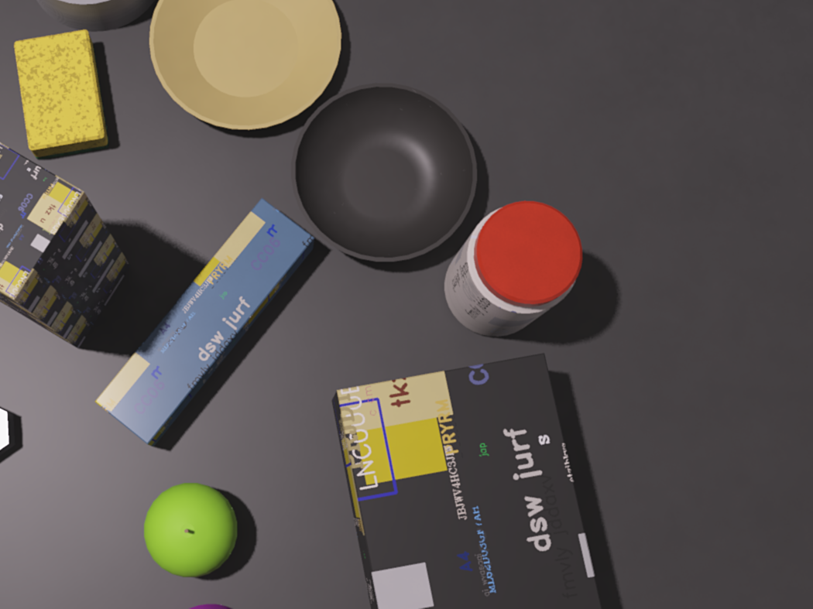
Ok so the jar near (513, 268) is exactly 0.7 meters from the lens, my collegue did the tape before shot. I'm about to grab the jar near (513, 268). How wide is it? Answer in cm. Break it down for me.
Depth ≈ 70.0 cm (given)
Edges: (478, 223), (544, 311)
Apparent size = √((544 − 478)² + (311 − 223)²) = 110 px
Focal length ≈ 1100 px
Real size = depth × apparent size / focal length = 70.0 × 110 / 1100 = 7.0 cm
